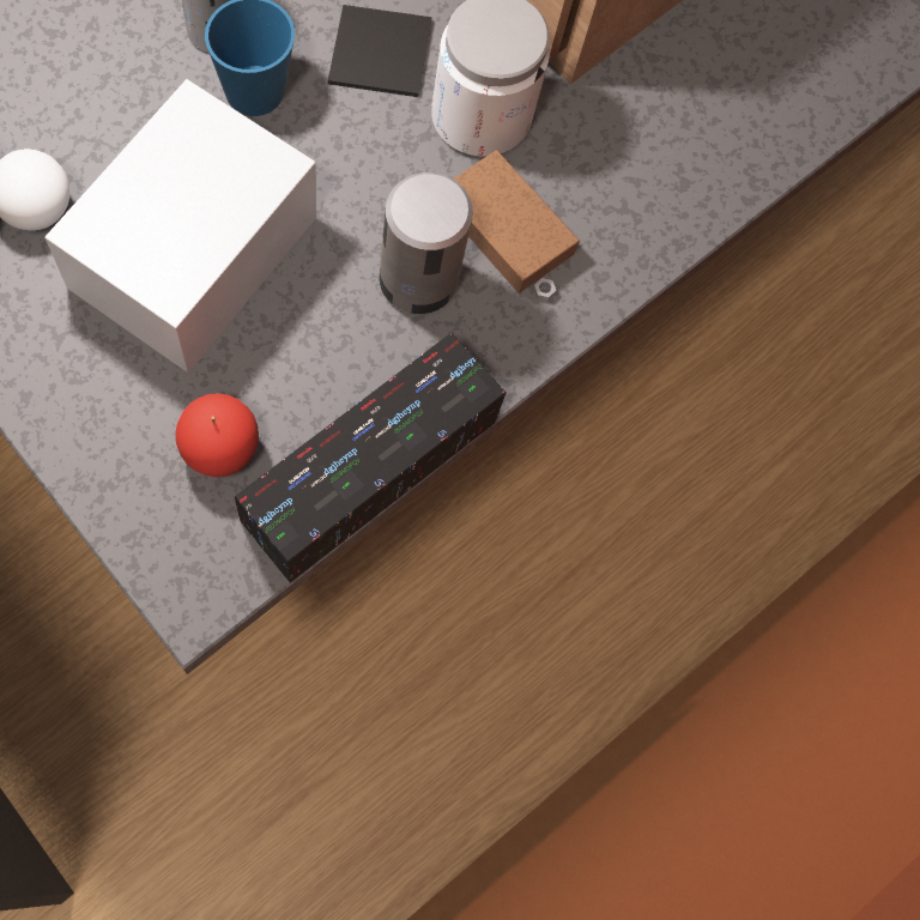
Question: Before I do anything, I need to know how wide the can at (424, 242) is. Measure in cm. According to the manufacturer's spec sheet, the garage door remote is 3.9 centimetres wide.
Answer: 6.3 centimetres

